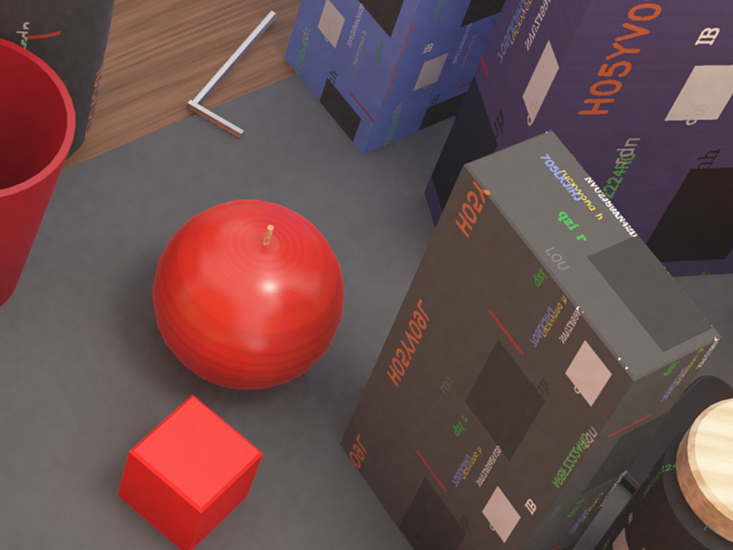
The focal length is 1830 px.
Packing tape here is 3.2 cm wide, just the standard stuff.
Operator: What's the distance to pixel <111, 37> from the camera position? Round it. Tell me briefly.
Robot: 86 cm, roughly.
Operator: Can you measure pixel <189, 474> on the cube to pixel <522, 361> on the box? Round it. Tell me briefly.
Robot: I get 15 cm.
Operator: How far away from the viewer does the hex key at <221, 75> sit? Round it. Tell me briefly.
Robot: Approximately 86 cm.
